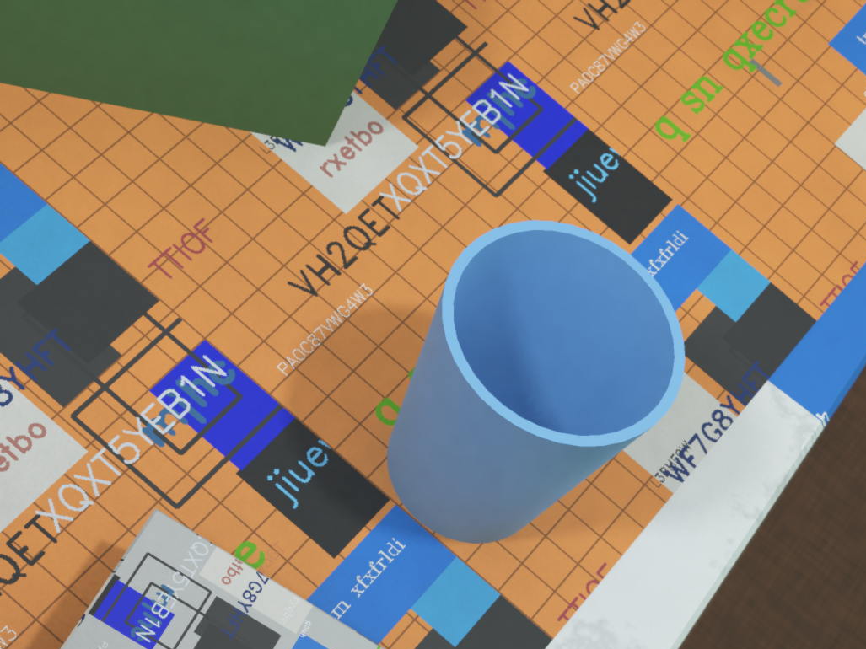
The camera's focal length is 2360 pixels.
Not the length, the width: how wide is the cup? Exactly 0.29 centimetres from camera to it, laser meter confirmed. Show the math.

0.29 centimetres can't be right, so I'll go by the picture.
Distance ≈ 60.5 cm
Edge pixels: (422, 349), (646, 430)
Size in pixels = √((646 − 422)² + (430 − 349)²) = 238 px
True size = distance × size in pixels ÷ focal length = 60.5 × 238 ÷ 2360 = 6.1 cm
